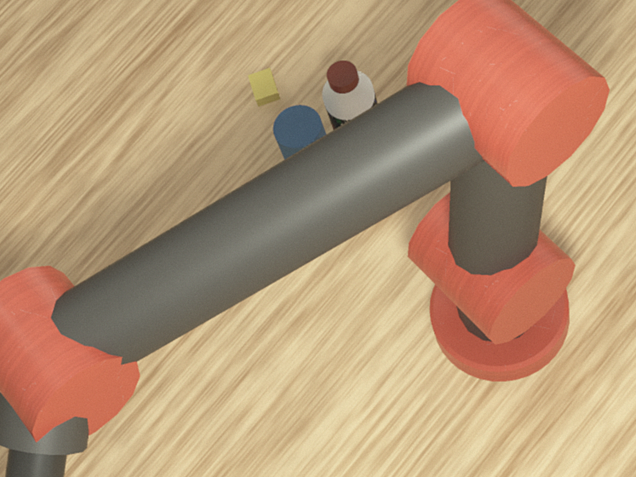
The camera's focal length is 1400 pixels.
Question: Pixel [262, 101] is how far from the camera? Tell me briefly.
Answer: In camera coordinates, pixel [262, 101] has a depth of 147.7 cm.

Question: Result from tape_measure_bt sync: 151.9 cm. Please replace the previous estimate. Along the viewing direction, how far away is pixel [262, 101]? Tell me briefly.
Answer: The z-distance from the camera to pixel [262, 101] is 151.9 cm.

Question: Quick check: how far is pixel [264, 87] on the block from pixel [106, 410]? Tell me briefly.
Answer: Between pixel [264, 87] on the block and pixel [106, 410], the distance is 50.2 cm.

